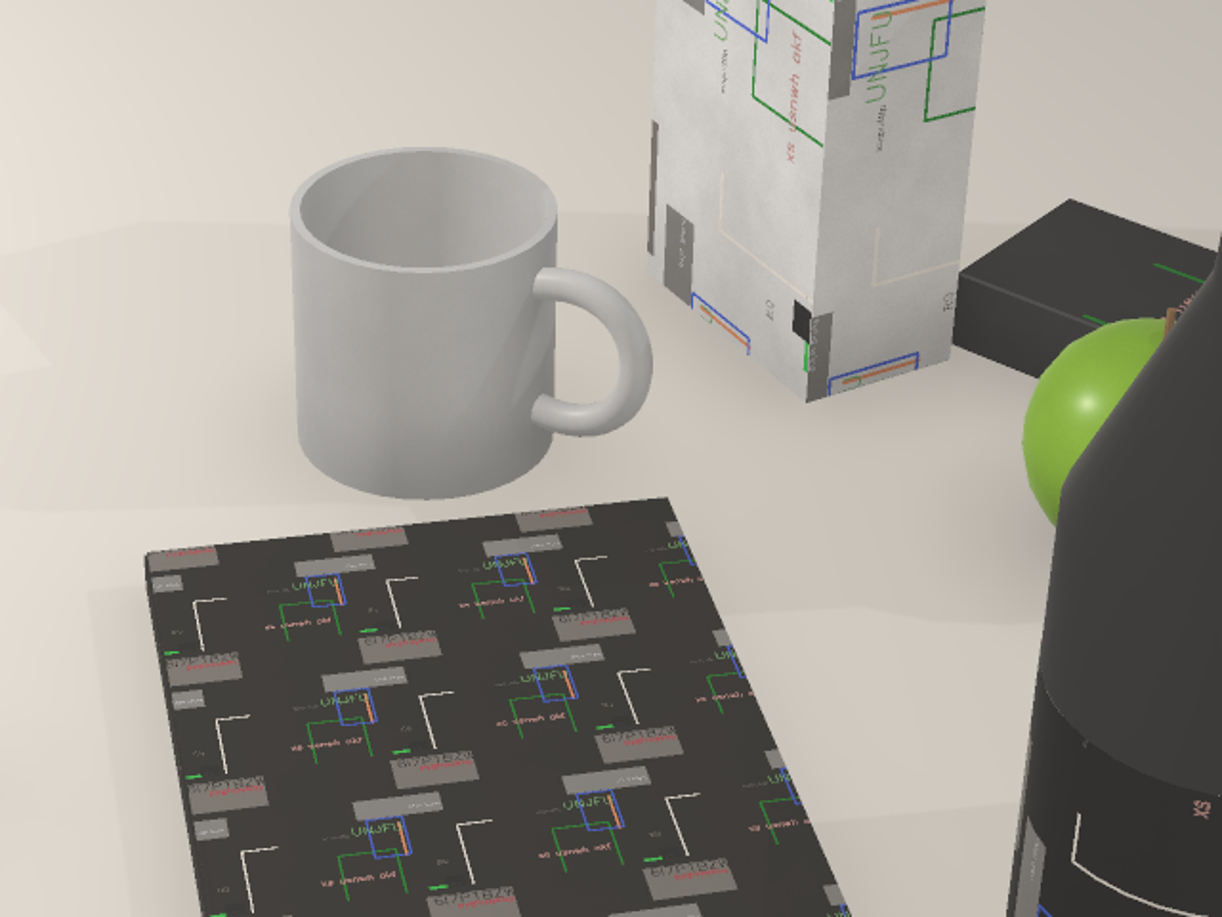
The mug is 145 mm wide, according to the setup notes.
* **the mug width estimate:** 145 mm
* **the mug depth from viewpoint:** 1208 mm
